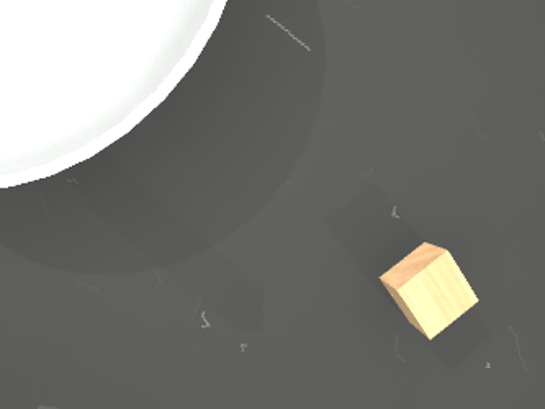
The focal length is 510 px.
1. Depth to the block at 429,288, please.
13.7 cm
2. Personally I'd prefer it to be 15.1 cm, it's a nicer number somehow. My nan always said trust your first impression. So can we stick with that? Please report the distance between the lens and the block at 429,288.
13.7 cm
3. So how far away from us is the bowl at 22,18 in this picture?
14 cm
